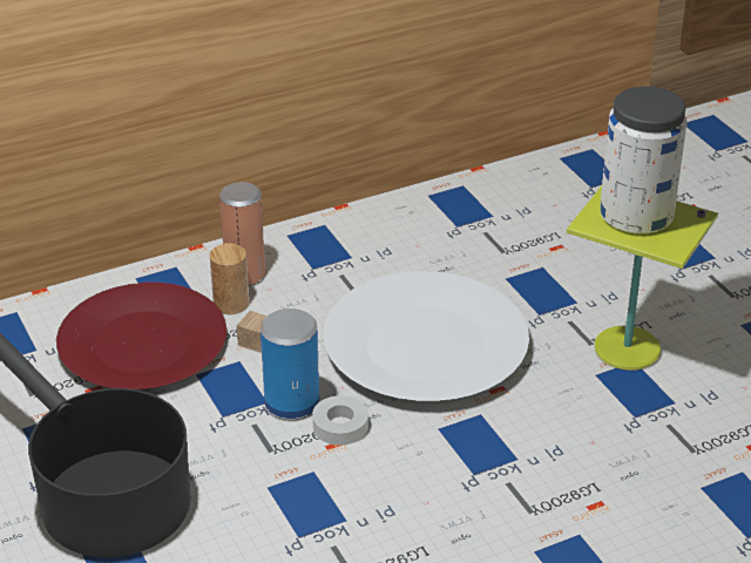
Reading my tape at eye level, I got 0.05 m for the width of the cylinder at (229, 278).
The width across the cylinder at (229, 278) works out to 0.05 m.
